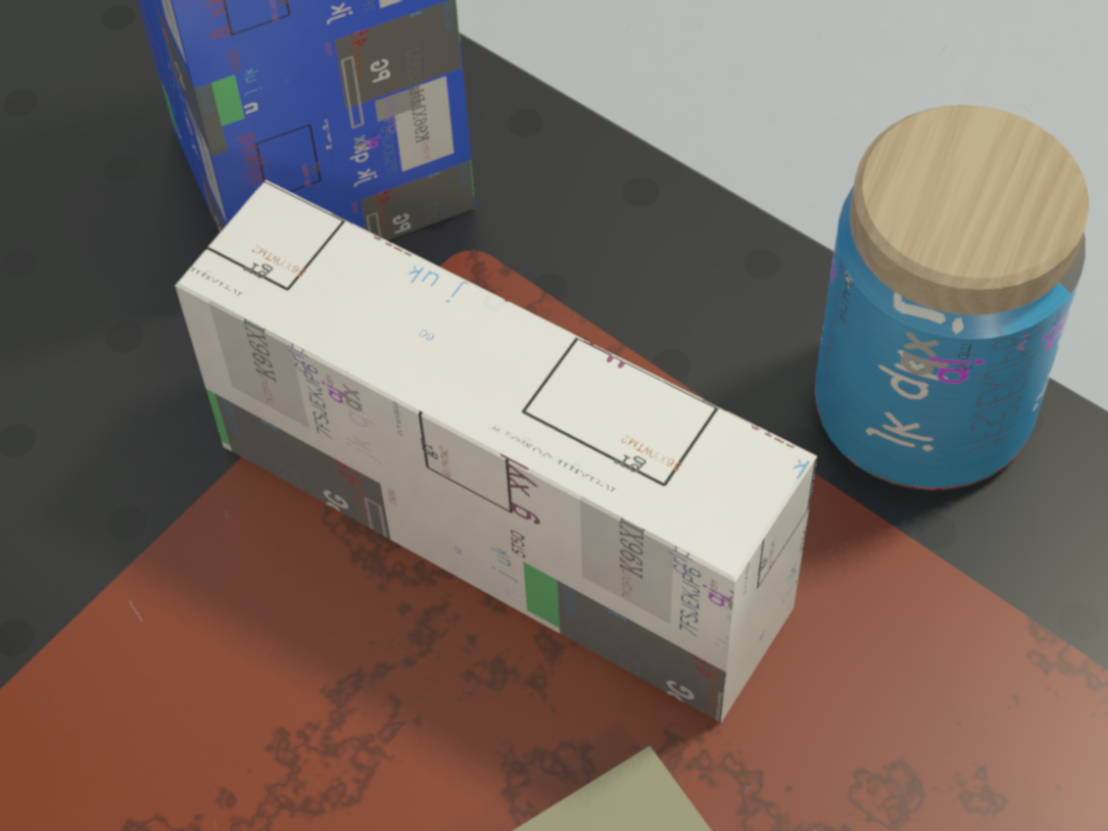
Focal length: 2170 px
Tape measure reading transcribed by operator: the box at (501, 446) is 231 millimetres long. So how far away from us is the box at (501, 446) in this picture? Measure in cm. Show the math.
True span = 23.1 cm, as given
Edges: (189, 268), (793, 603)
Span in pixels = sqrt((793 - 189)**2 + (603 - 268)**2) = 691 px
Depth = focal length * true span / span in pixels = 2170 * 23.1 / 691 = 72.5 cm
